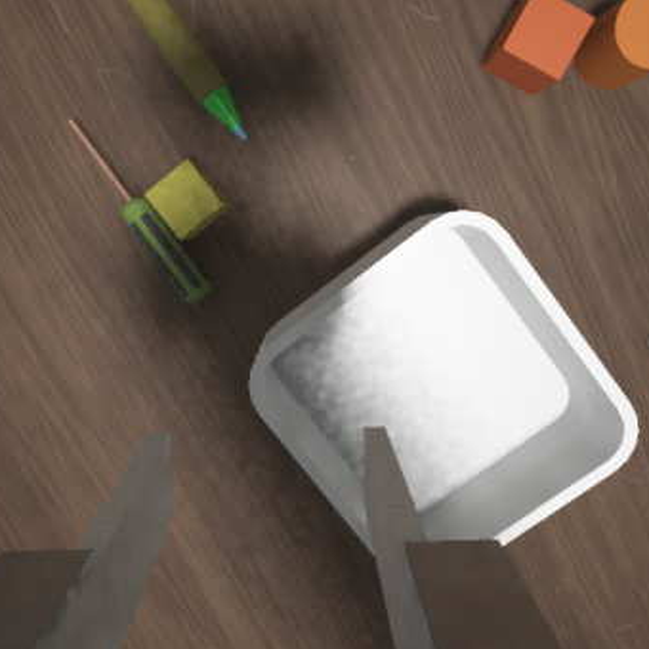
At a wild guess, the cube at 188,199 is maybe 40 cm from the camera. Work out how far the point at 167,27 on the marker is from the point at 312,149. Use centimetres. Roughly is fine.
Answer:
9 cm.
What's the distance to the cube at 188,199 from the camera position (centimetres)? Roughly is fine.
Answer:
25 cm.
